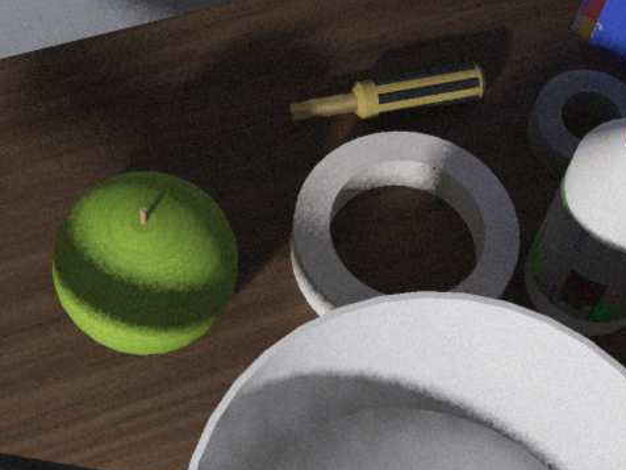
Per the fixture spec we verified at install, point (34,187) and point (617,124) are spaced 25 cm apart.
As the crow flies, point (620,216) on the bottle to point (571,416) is 8 cm.
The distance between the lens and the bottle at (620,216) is 52 cm.
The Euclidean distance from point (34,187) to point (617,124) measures 25 cm.
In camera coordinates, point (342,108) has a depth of 63 cm.
